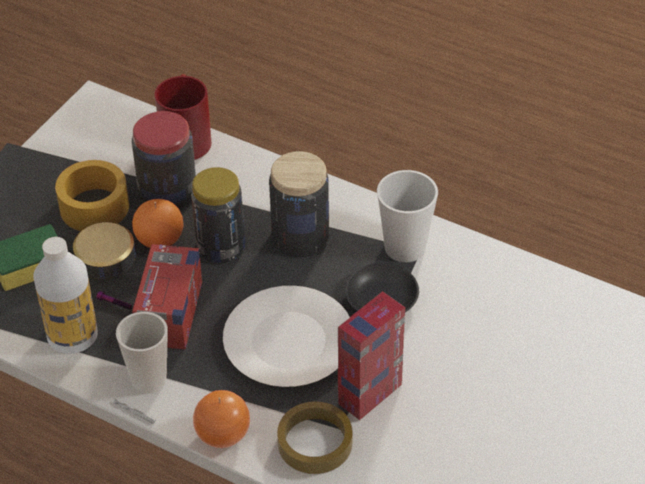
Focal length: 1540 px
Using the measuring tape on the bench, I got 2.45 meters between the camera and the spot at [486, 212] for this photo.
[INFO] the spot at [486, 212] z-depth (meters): 2.45
